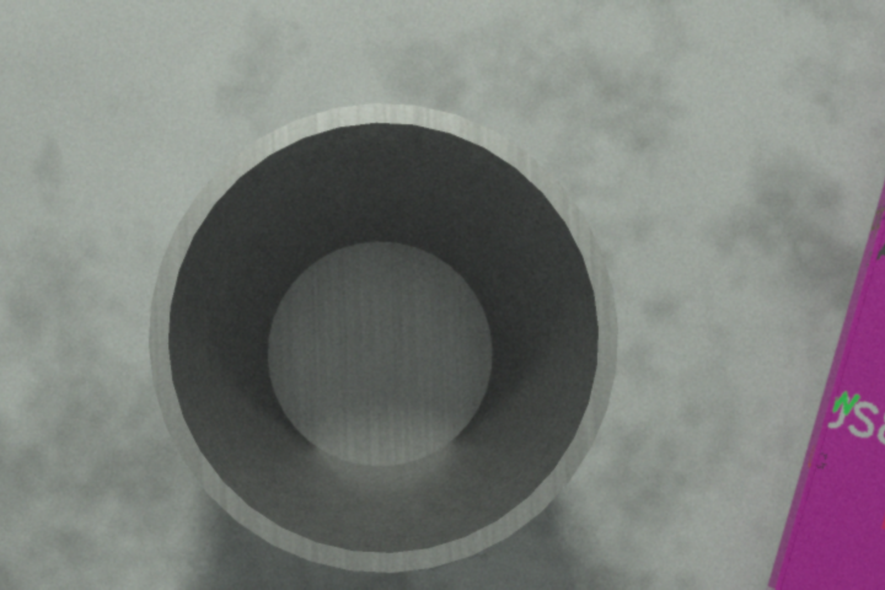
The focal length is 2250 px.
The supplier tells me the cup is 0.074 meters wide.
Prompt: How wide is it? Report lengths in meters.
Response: 0.074 meters

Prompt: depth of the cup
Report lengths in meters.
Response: 0.458 meters

